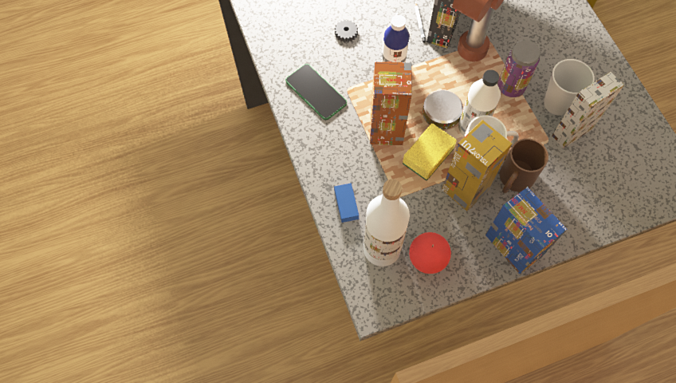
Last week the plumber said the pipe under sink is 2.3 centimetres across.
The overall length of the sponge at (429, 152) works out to 11 centimetres.
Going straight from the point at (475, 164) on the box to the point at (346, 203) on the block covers 29 centimetres.
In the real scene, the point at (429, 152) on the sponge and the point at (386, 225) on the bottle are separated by 30 centimetres, point to point.
